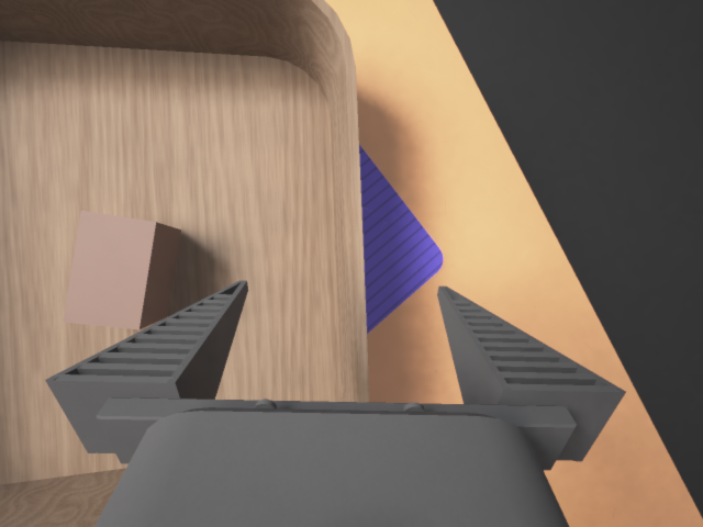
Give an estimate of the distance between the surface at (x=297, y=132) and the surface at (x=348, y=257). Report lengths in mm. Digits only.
114
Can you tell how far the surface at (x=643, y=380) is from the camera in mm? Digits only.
1174
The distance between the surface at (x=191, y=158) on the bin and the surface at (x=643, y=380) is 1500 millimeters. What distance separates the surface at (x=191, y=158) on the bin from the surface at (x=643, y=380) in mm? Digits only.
1500
